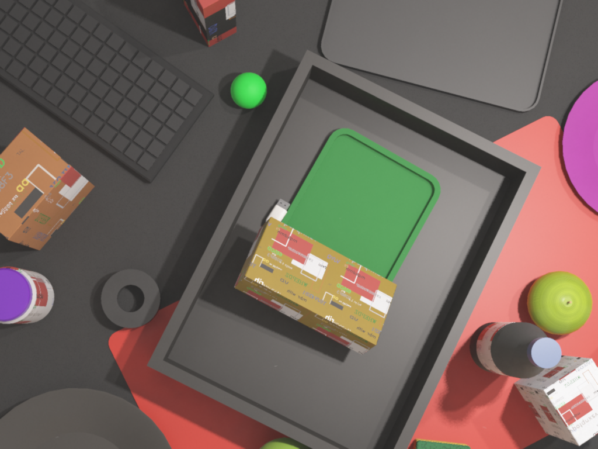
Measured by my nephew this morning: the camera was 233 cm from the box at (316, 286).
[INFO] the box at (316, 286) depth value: 233 cm
